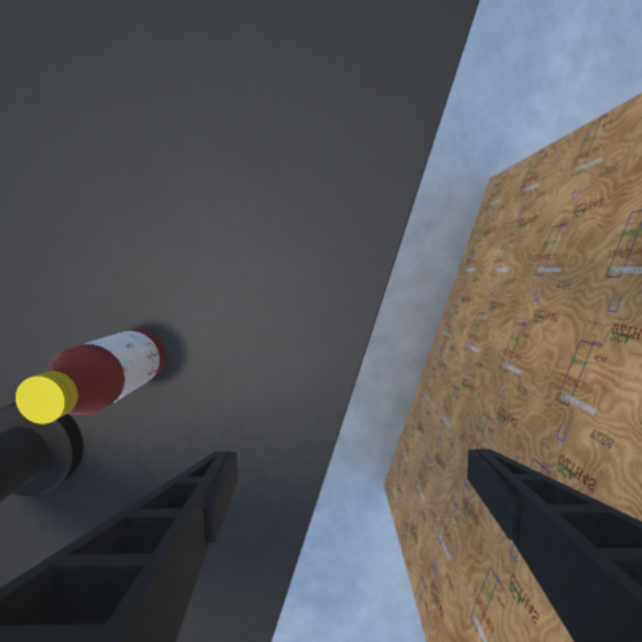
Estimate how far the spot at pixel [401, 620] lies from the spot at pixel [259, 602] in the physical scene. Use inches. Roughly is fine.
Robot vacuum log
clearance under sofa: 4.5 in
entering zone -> About 45 in apart.
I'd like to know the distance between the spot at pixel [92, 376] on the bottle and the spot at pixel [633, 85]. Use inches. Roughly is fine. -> That's roughly 57 in.
